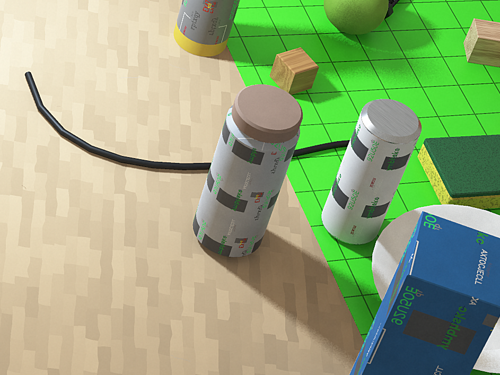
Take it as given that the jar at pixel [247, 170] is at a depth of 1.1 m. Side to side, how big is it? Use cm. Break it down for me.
Depth: about 110.0 cm, as given
Edge pixels: (213, 158), (282, 183)
Span in the image = sqrt((282 - 213)^2 + (183 - 158)^2) = 73 px
Focal length: about 1750 px
Physical span = depth * span in the image / focal length = 110.0 * 73 / 1750 = 4.6 cm
